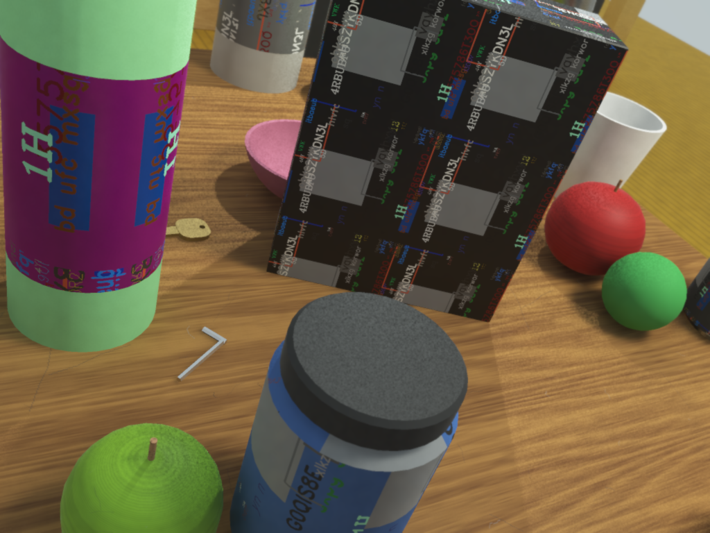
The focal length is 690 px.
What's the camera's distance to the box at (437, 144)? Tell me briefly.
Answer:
The camera is 0.39m from the box at (437, 144).
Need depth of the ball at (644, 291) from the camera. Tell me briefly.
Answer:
Around 0.472m.
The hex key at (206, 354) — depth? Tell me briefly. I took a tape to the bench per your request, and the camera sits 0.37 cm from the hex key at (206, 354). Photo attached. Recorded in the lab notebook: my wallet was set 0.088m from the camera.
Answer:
Roughly 0.37m. The 0.37 cm figure must have the wrong number or unit.
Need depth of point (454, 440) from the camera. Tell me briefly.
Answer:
Its depth is about 0.373m.
